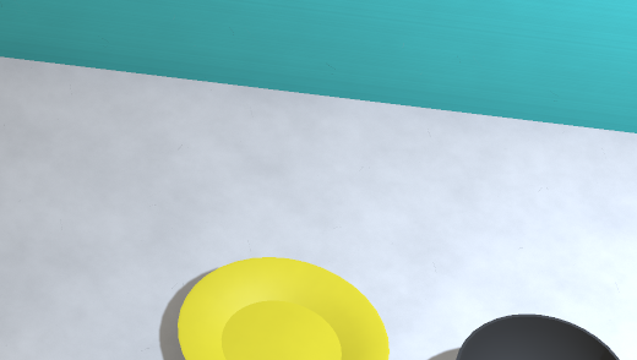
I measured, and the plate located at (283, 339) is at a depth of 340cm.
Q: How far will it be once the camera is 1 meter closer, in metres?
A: 2.4 meters
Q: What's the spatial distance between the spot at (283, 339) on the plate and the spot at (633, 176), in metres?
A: 0.55 meters
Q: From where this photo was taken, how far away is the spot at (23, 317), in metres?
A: 3.36 meters
